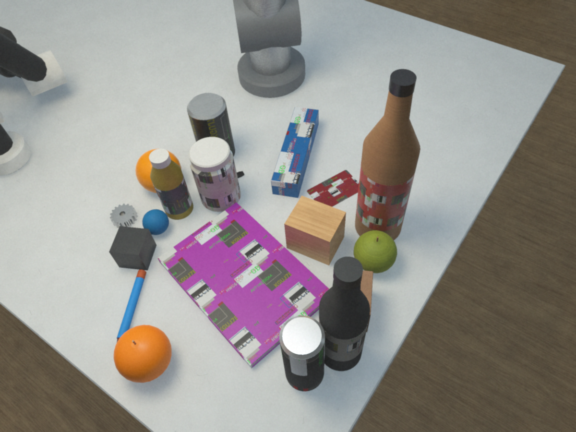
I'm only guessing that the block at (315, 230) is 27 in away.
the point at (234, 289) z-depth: 29.2 in
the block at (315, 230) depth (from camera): 28.7 in
